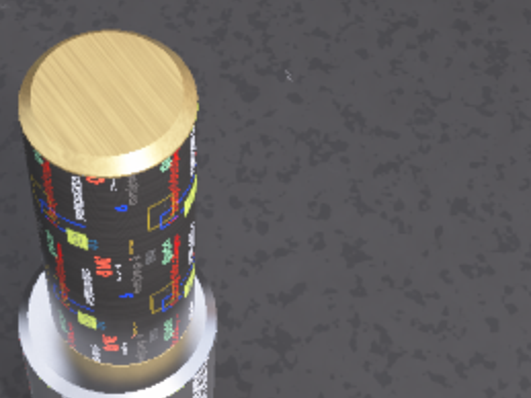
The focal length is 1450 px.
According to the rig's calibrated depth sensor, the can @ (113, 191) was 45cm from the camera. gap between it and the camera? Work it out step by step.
Distance = 45.0 cm (as stated)
There's nothing to calculate: the depth is 45.0 cm.
